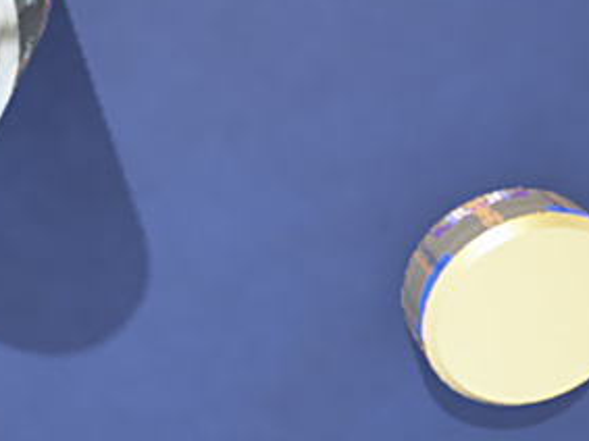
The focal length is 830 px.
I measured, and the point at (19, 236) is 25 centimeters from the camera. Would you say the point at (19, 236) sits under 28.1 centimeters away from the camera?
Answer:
yes
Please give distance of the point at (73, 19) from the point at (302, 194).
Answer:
8.7 centimeters
